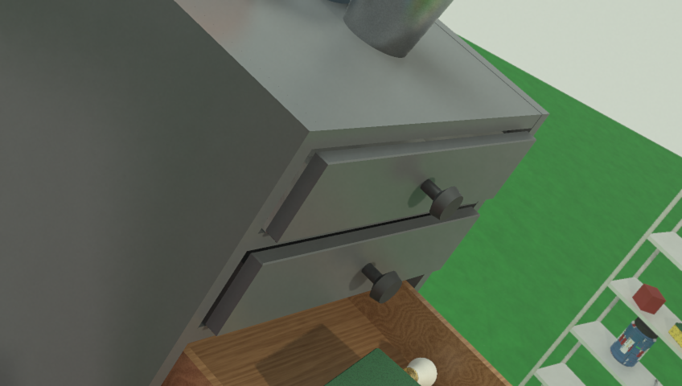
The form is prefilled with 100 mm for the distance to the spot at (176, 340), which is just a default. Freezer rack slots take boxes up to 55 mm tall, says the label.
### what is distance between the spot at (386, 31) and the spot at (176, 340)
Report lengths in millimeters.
282 mm

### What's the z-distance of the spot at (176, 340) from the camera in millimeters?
747 mm

